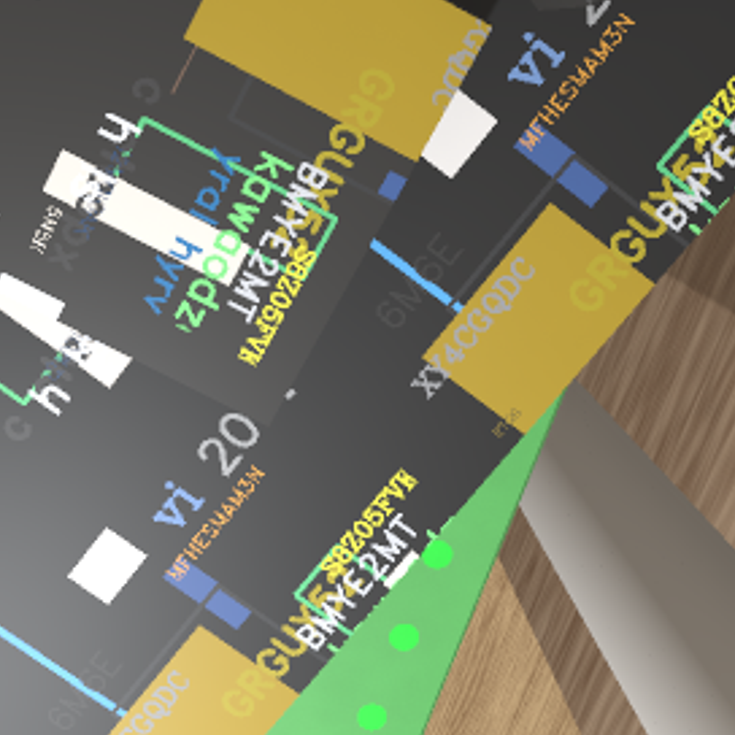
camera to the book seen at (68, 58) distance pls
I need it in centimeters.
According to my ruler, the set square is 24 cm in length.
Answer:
33.9 cm.
